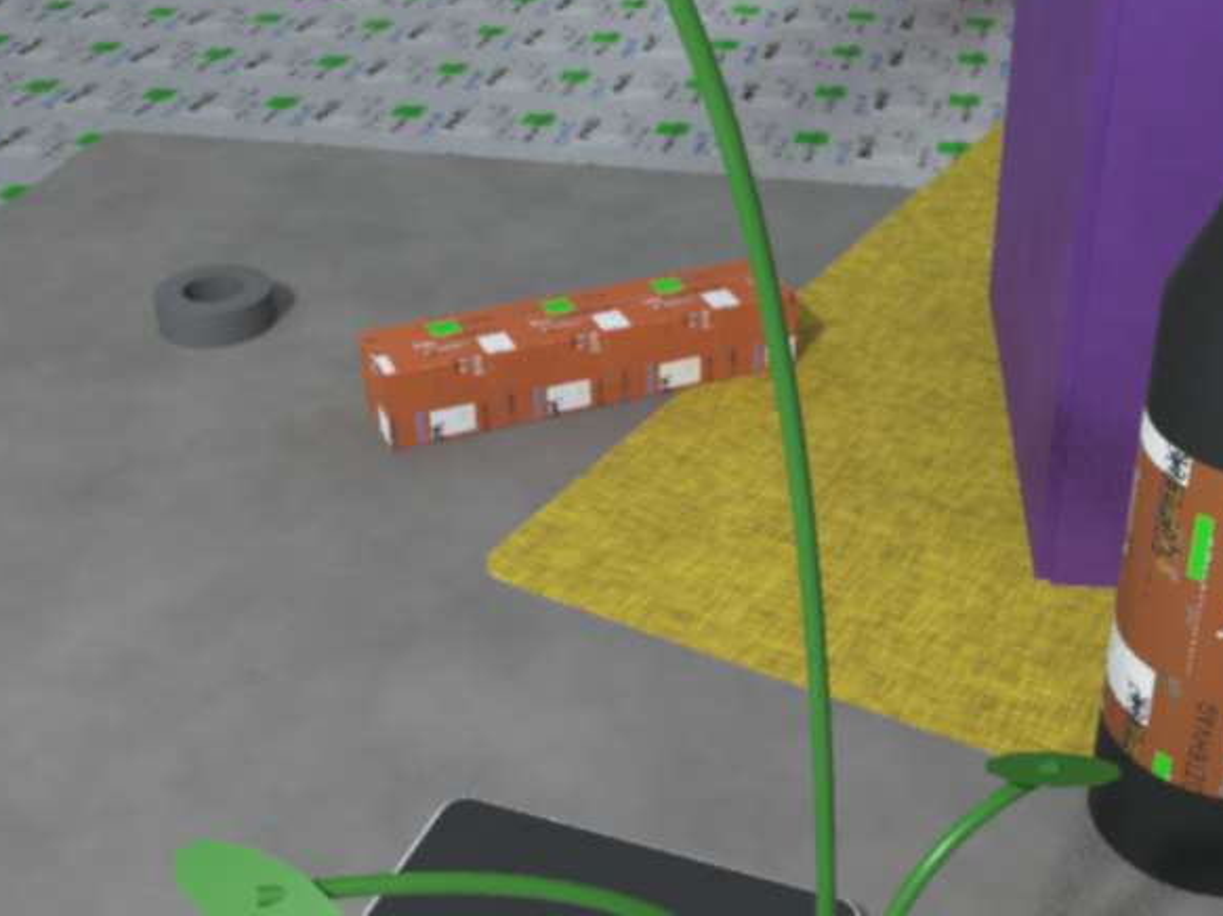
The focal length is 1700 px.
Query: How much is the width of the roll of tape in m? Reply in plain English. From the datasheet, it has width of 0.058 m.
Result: The stated value is 0.058 m.
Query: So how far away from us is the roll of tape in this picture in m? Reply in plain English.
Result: Depth: 0.862 m.
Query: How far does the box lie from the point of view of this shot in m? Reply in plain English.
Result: The depth is 0.784 m.
